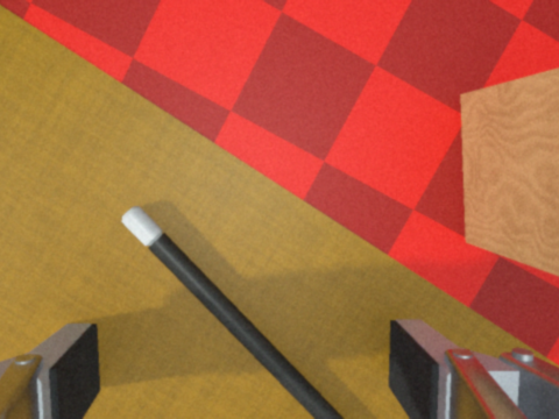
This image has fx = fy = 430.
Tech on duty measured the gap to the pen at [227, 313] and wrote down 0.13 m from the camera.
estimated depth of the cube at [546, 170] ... 0.104 m
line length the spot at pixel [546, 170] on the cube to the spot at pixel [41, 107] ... 0.136 m
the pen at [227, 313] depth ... 0.13 m
